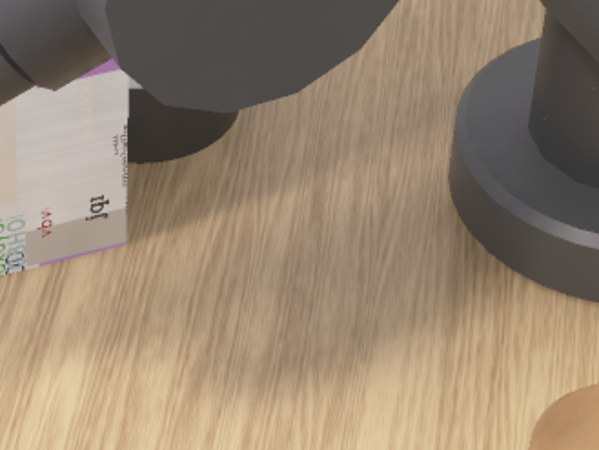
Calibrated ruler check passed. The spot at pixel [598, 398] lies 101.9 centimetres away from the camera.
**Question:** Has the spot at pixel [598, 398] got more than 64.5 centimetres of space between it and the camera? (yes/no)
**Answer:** Yes.

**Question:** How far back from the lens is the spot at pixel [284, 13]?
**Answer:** Around 98.6 centimetres.

